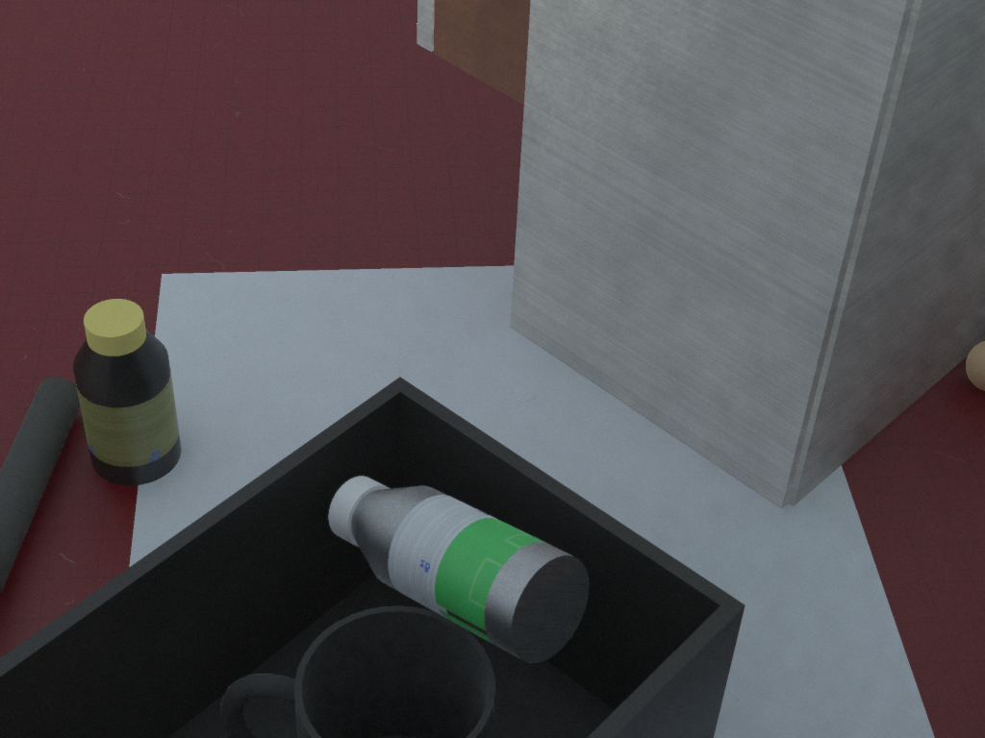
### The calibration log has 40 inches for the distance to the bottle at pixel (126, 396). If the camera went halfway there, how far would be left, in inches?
20 inches

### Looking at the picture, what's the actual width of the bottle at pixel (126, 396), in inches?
approx. 2.4 inches

